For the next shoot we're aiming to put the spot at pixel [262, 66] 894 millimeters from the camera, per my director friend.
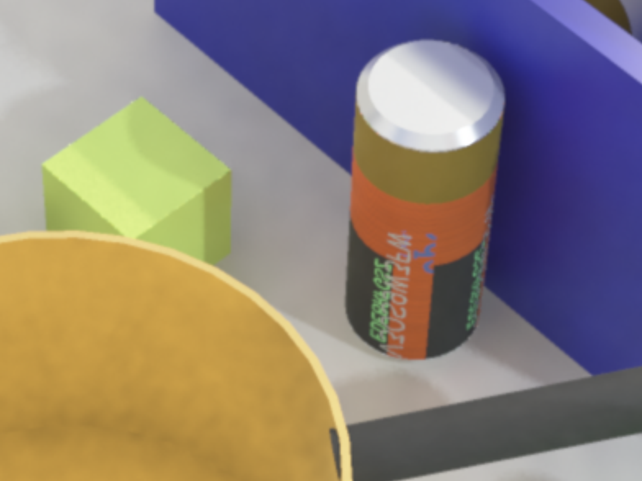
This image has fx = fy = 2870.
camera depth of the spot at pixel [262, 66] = 1185 millimeters.
